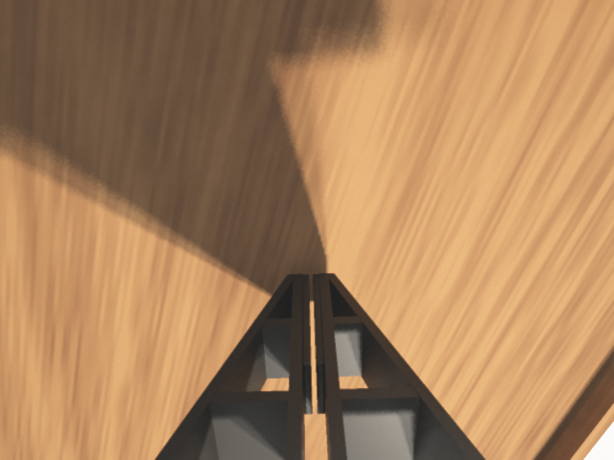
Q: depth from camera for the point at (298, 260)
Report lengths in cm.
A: 11.5 centimeters.
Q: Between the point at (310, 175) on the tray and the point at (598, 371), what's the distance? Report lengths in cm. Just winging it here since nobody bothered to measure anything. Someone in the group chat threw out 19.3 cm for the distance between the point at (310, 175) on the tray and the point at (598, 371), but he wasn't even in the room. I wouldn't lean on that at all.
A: 10.4 centimeters.
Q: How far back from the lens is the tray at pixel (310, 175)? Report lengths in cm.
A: 10.6 centimeters.
